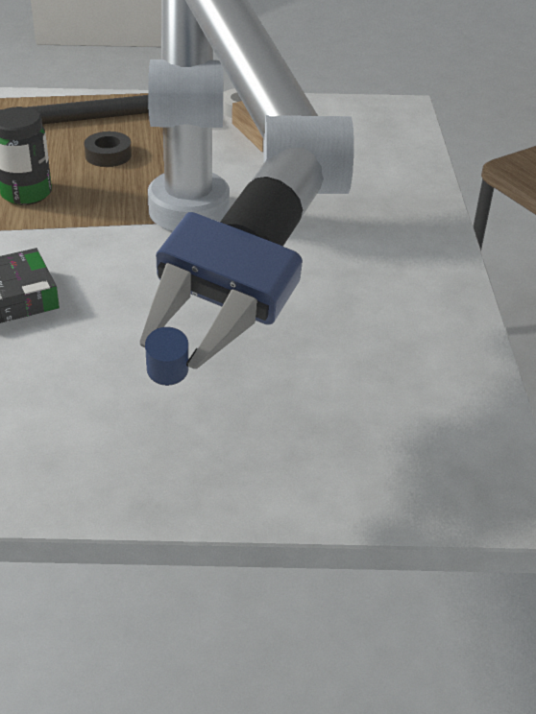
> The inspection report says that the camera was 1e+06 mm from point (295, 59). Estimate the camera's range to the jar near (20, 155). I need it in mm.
1058 mm
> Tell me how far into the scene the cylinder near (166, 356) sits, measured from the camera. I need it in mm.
707 mm
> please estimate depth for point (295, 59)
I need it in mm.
That 1e+06 mm doesn't fit this picture. I'd estimate 3512 mm.
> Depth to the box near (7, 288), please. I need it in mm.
939 mm
